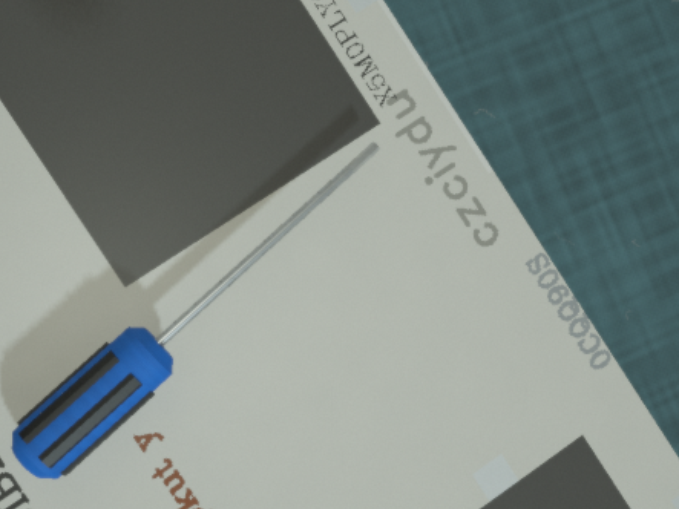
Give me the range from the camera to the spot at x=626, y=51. 25 cm.
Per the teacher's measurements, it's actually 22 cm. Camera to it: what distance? 22 cm.
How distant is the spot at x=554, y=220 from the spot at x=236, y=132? 9 cm.
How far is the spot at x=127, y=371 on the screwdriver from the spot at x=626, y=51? 16 cm.
